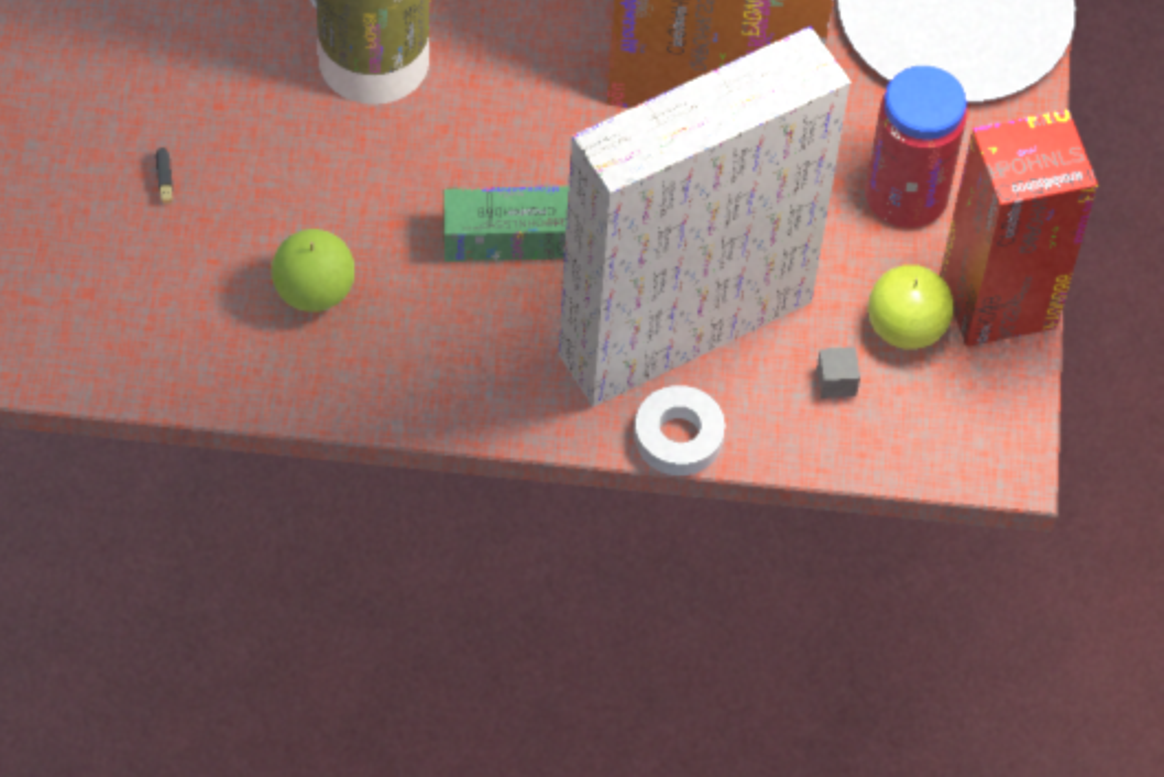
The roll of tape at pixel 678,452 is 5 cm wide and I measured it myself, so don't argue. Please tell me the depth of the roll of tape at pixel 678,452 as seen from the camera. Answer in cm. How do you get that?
Physical size = 5.0 cm (from the question)
Edge pixels: (637, 430), (722, 430)
Size in pixels = 722 − 637 = 85 px
Focal length ≈ 3700 px
Depth = focal length × physical size ÷ size in pixels = 3700 × 5.0 ÷ 85 = 217.6 cm
